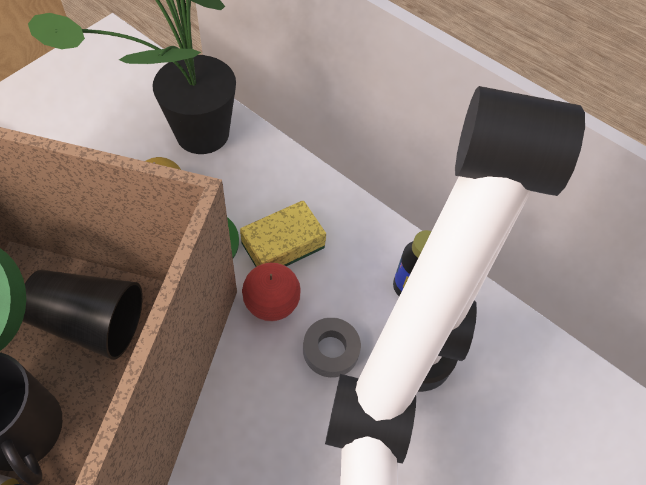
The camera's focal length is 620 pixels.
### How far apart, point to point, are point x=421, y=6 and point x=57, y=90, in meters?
1.445 metres

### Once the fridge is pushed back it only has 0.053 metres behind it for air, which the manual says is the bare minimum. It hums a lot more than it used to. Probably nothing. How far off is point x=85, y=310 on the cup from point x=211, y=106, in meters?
0.291 metres

